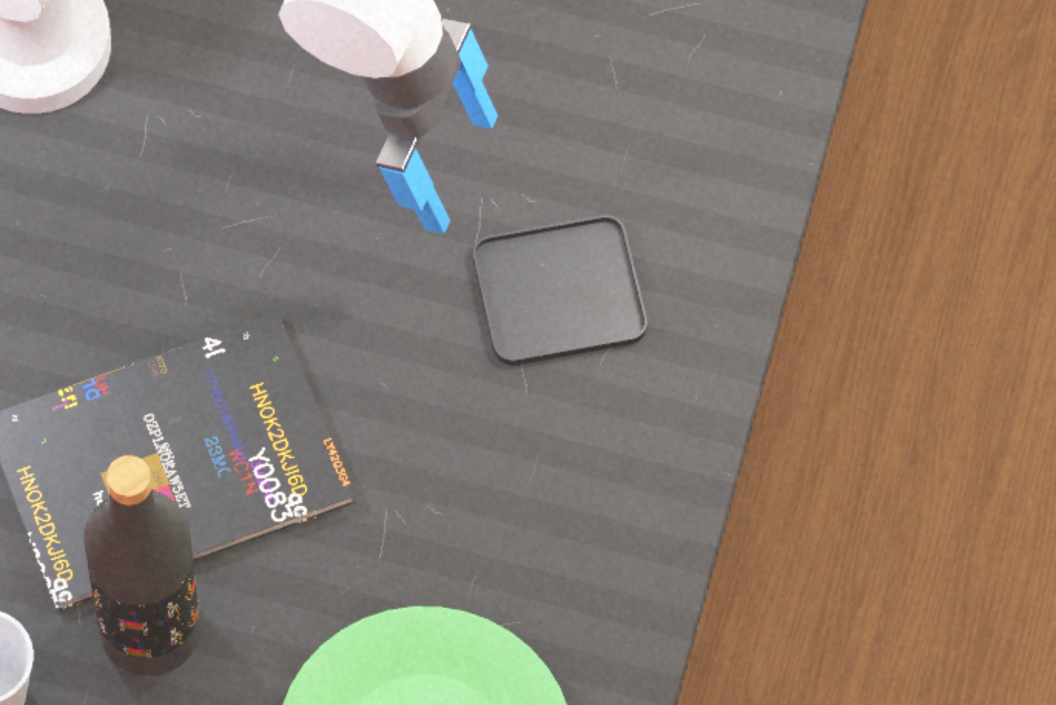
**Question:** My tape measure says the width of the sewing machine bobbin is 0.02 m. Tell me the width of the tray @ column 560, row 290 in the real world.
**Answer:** Around 0.12 m

